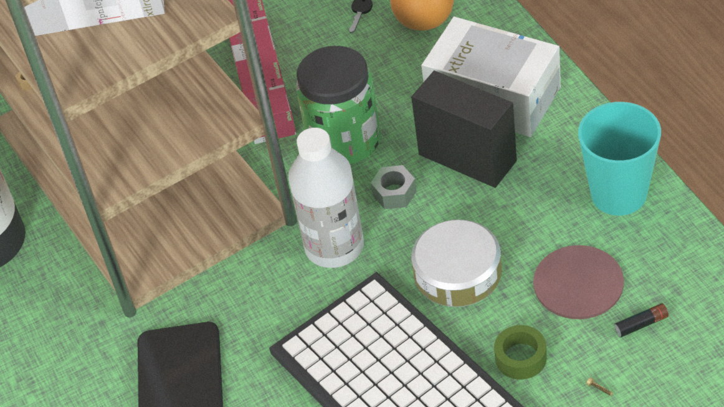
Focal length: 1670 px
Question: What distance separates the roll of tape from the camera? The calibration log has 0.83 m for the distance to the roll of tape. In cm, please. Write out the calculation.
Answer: Depth ≈ 83.0 cm (as stated)
There's nothing to calculate: the depth is 83.0 cm.
